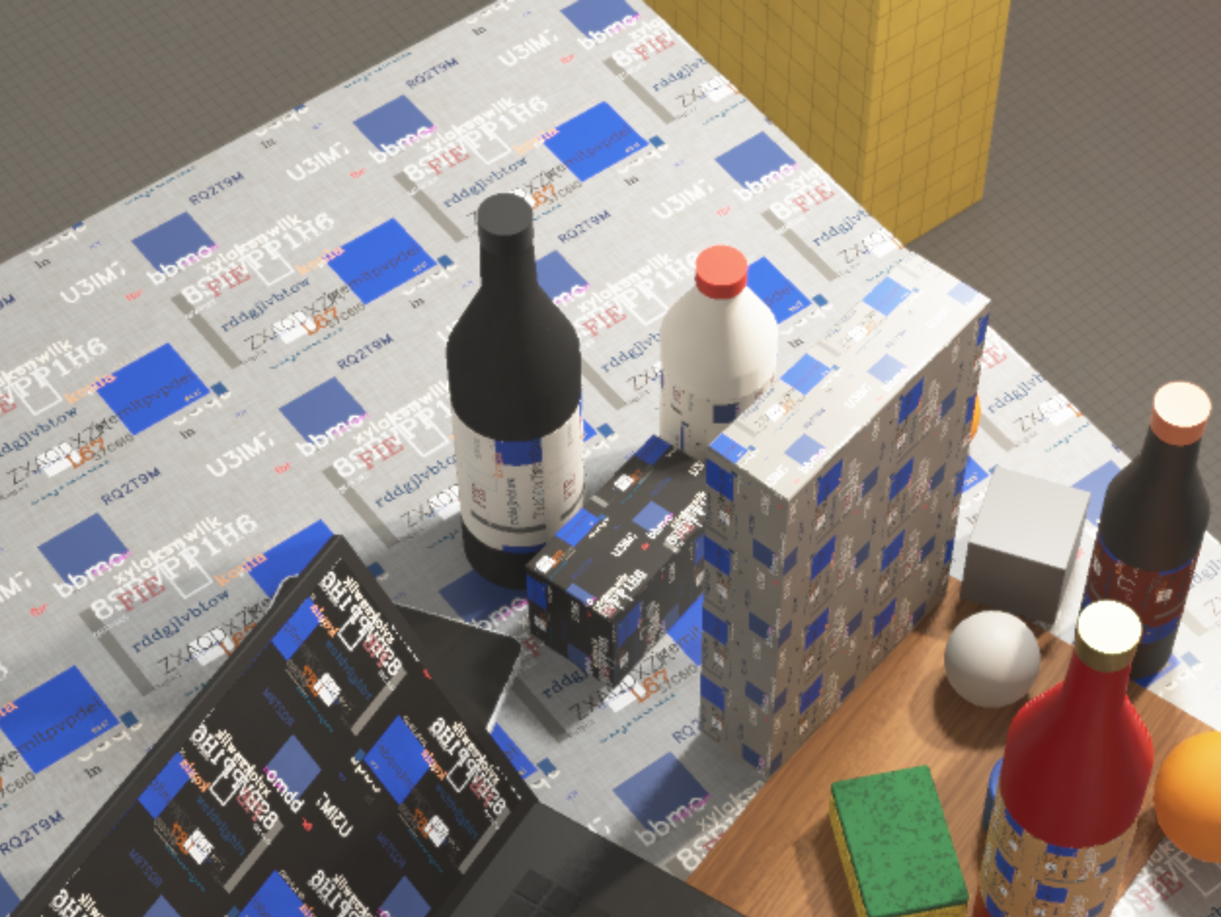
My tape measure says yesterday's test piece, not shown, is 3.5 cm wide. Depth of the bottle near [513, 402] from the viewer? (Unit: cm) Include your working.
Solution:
Real span ≈ 7.3 cm
Edge pixels: (450, 394), (581, 389)
Span in pixels = √((581 − 450)² + (394 − 389)²) = 131 px
Focal length ≈ 2900 px
Depth = focal length × real span / span in pixels = 2900 × 7.3 / 131 = 161.6 cm
